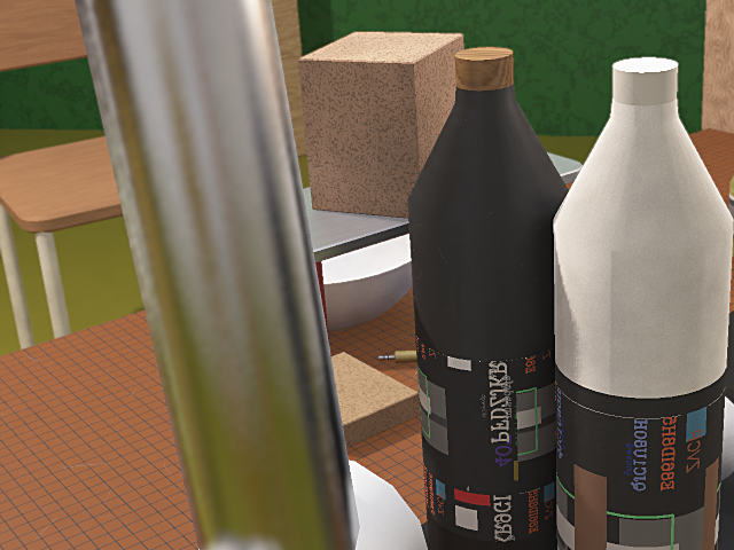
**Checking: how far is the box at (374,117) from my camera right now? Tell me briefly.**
Estimated at 67.3 centimetres.

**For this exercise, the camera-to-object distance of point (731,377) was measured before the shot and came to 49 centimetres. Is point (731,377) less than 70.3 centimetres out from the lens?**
Yes.

